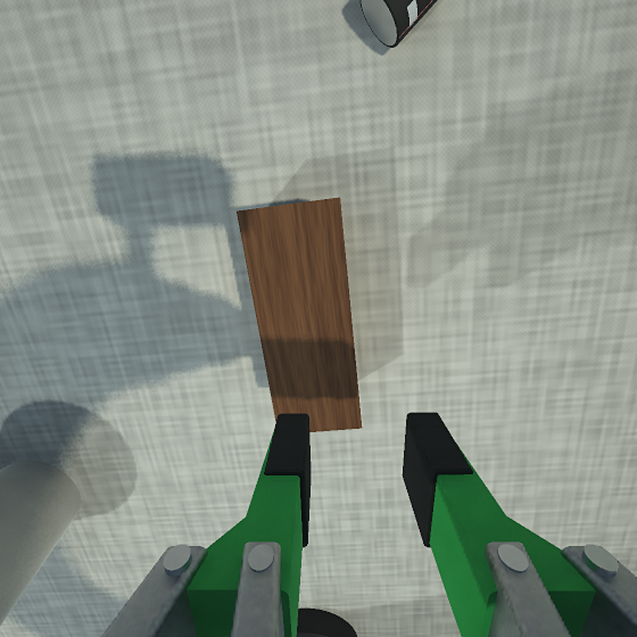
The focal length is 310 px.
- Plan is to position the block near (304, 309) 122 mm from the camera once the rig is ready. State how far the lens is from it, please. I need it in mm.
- Around 140 mm.
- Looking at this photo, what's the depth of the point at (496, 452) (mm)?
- About 214 mm.
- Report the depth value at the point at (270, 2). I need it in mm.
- Looks like 146 mm.
